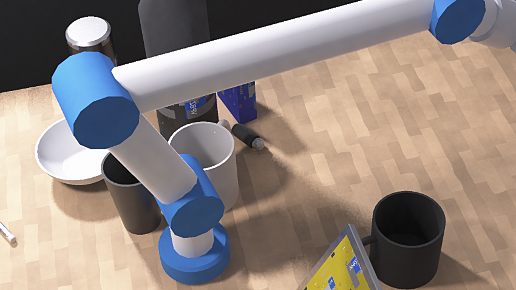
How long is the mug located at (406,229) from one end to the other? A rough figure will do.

12 cm.

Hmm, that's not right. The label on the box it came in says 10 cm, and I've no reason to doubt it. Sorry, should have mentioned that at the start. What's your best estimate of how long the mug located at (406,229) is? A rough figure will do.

10 cm.

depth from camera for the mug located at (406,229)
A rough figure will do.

95 cm.

